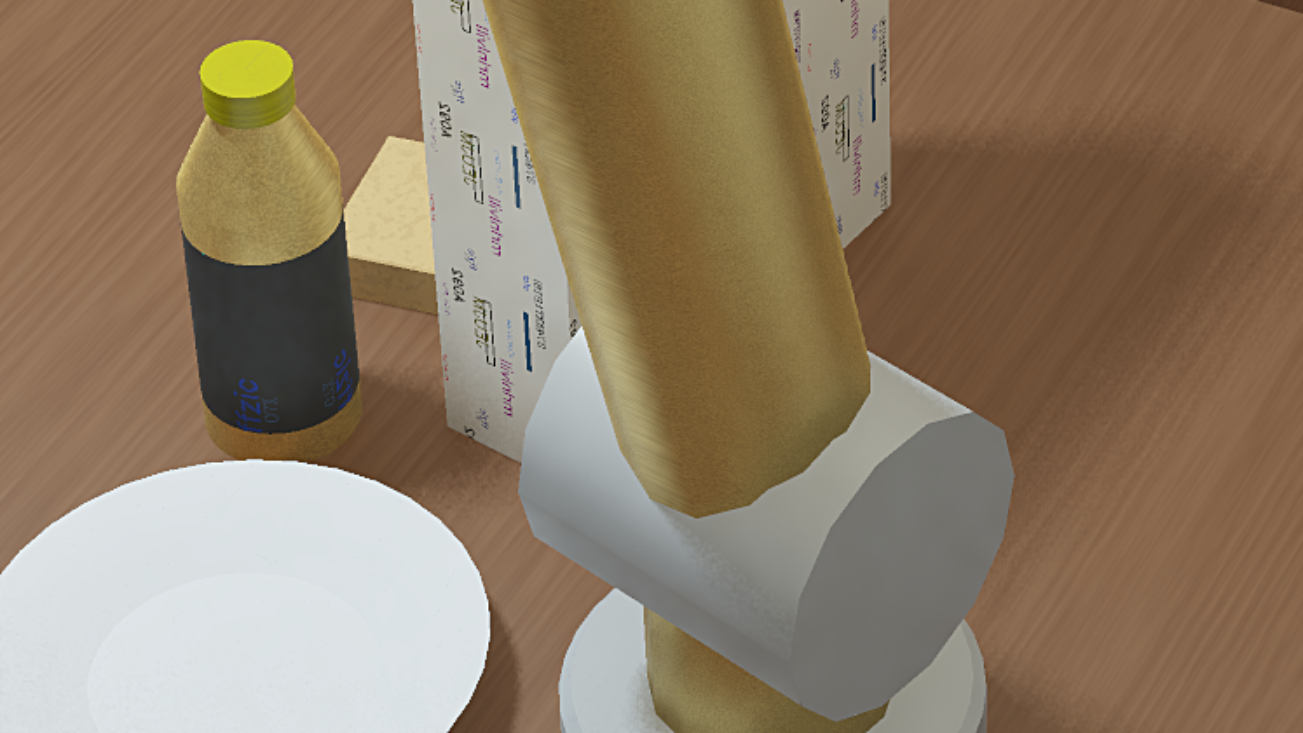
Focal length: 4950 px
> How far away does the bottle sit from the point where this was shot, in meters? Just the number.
1.62
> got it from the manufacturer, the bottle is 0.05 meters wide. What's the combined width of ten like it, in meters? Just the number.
0.5
